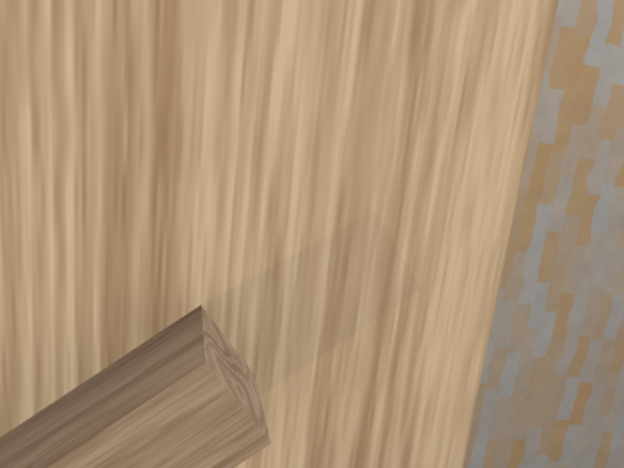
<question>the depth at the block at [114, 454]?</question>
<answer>18.3 cm.</answer>
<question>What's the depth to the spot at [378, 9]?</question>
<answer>20.1 cm.</answer>
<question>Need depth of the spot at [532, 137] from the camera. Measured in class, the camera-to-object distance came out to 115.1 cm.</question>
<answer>115.1 cm.</answer>
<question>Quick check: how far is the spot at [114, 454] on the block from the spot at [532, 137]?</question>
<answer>111.4 cm.</answer>
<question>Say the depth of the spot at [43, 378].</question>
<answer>20.4 cm.</answer>
